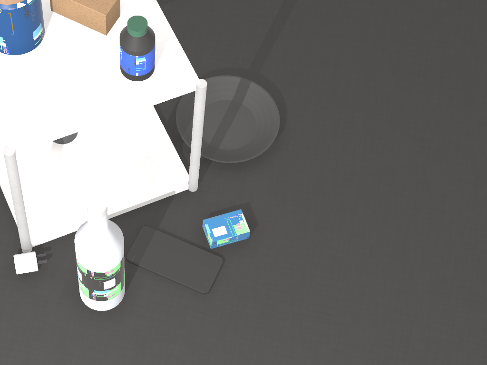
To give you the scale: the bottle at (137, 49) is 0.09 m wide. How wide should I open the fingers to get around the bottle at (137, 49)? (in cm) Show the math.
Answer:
Physical span ≈ 9.0 cm (from the question)
So the width is 9.0 cm.
